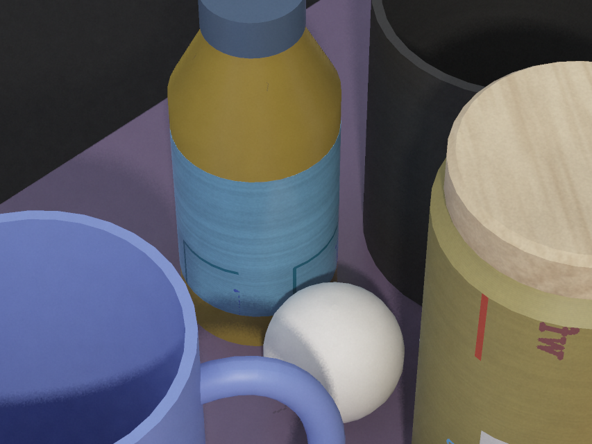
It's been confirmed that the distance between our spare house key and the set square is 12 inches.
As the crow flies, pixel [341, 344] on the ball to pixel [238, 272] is 1.7 inches.
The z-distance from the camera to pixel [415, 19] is 23.1 inches.
